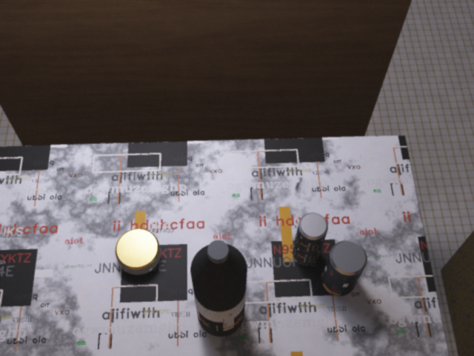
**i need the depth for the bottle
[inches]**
36.5in

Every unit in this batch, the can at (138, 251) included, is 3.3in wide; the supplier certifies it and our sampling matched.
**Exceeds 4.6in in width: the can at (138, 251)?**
nope

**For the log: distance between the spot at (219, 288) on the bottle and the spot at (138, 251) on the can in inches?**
12.2in

